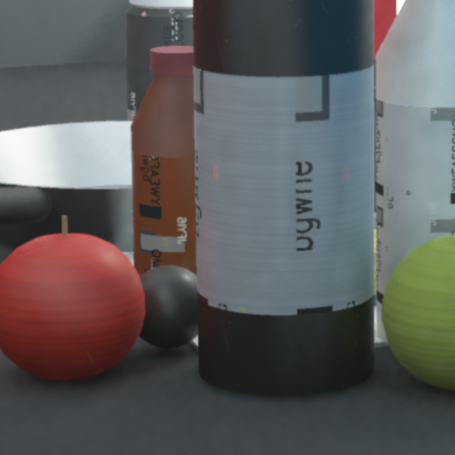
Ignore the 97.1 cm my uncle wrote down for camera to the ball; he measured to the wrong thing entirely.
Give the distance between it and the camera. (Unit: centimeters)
108.6 cm.

